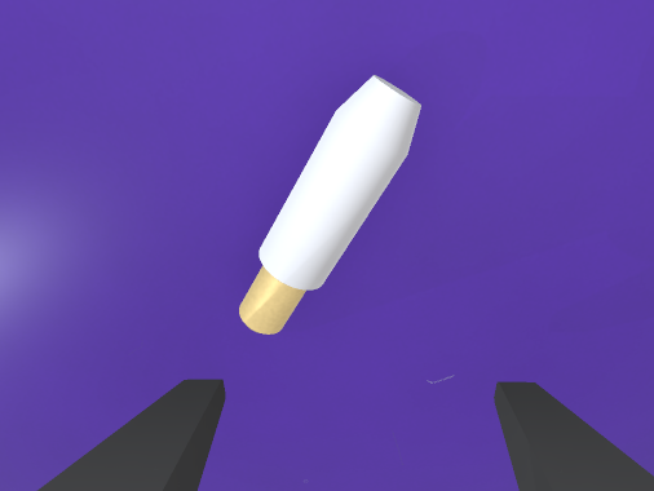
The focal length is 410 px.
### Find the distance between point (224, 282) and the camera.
Approximately 83 millimetres

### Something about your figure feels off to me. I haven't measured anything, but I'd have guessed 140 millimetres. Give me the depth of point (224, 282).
Approximately 83 millimetres

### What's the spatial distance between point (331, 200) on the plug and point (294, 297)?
Approximately 20 millimetres

